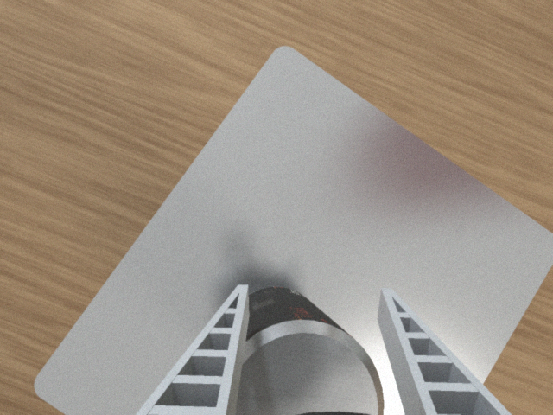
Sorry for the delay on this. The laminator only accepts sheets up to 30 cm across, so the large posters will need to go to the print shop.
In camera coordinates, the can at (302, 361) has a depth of 16 cm.
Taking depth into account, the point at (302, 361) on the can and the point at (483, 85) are 25 cm apart.
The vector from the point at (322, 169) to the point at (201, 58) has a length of 11 cm.
